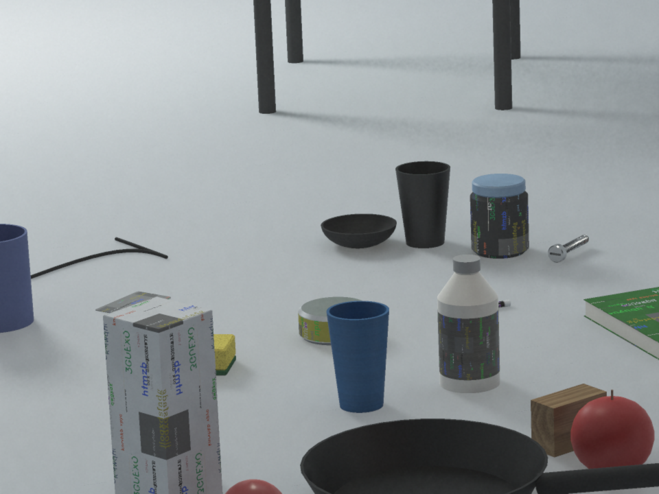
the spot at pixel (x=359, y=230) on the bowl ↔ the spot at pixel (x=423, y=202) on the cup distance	0.13 m.
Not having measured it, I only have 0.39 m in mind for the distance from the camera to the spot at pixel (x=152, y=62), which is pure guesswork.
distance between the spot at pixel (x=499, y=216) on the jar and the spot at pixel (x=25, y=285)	0.61 m.
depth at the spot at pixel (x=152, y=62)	4.53 m.
